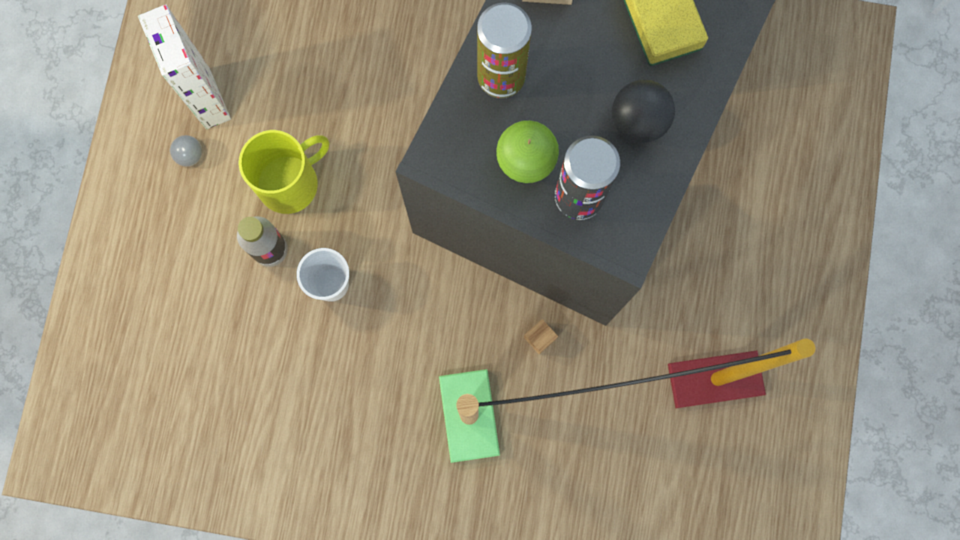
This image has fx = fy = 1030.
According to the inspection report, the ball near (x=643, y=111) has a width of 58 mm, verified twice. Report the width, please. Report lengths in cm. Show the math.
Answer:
True size ≈ 5.8 cm (your figure)
So the width is 5.8 cm.
